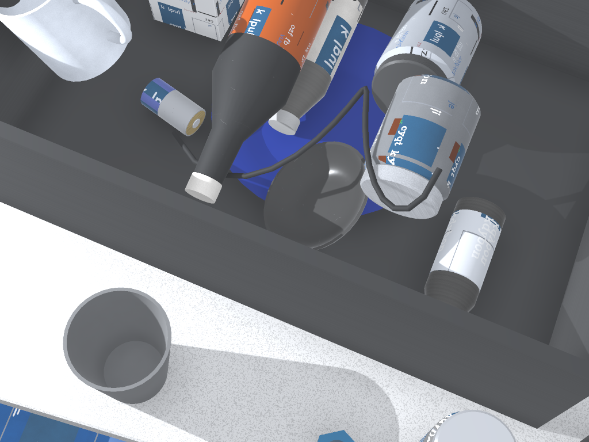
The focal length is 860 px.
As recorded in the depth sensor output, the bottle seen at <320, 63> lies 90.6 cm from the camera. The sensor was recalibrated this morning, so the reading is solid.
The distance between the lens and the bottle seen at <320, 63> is 90.6 cm.
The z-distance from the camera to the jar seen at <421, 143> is 75.2 cm.
